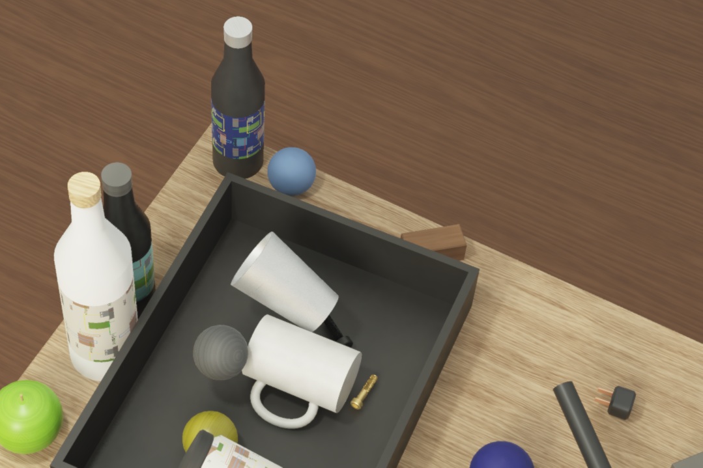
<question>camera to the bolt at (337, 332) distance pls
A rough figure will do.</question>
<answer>~177 centimetres</answer>
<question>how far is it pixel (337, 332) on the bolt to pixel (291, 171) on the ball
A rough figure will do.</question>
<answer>~20 centimetres</answer>
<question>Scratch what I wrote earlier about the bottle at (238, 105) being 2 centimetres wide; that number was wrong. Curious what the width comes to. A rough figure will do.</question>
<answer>~6 centimetres</answer>
